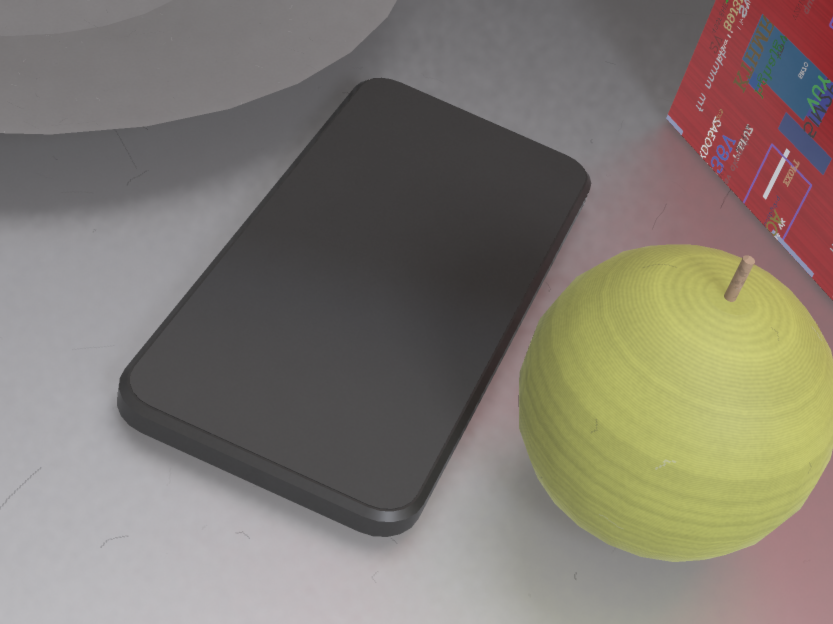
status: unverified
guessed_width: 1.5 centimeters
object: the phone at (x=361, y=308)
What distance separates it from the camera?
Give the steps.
True span: about 6.8 cm
Edge pixels: (237, 232), (496, 368)
Span in pixels = sqrt((496 - 237)^2 + (368 - 232)^2) = 293 px
Focal length: about 1530 px
Distance = focal length * true span / span in pixels = 1530 * 6.8 / 293 = 35.5 cm
